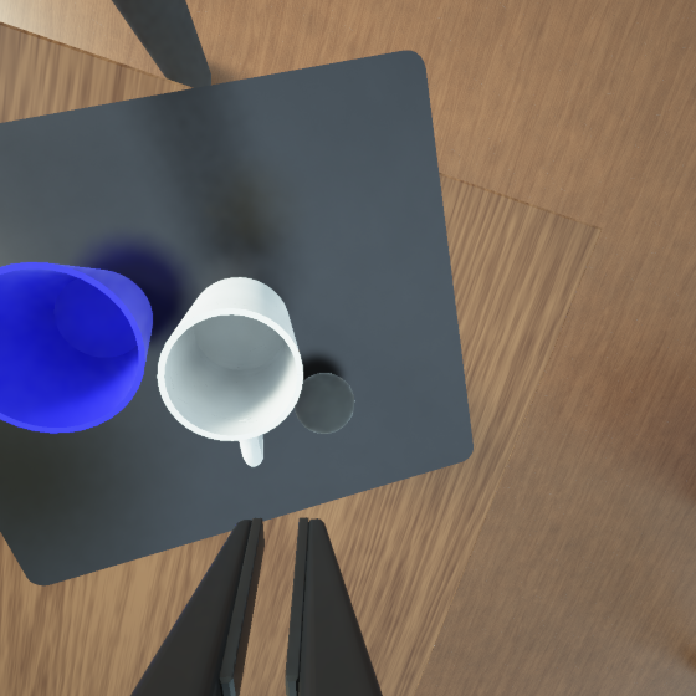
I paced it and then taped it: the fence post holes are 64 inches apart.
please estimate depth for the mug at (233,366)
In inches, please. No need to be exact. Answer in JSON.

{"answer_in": 12}

